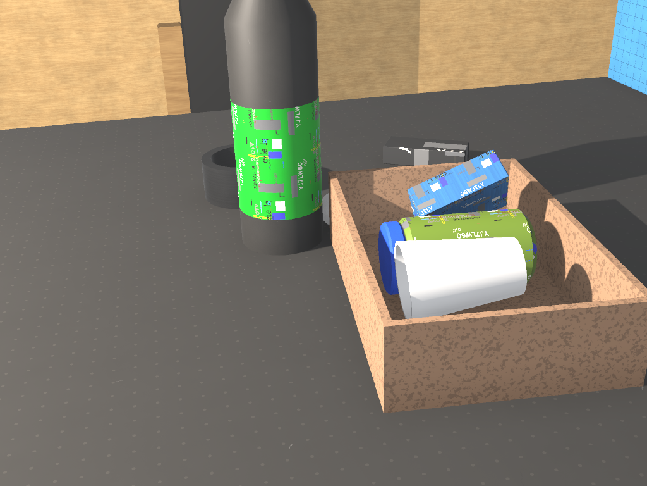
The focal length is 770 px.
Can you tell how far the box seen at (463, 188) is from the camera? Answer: 69.5 cm
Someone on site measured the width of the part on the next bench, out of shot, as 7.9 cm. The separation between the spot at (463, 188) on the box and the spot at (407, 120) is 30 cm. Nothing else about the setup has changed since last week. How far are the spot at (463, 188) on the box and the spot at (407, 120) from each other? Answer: 30 cm
